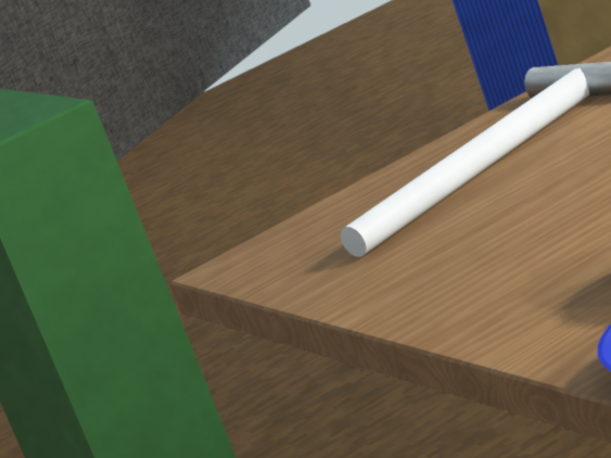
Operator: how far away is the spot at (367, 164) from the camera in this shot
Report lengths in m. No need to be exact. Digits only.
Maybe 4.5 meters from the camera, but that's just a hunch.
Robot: 4.8
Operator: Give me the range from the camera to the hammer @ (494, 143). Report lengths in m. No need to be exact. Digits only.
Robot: 1.6
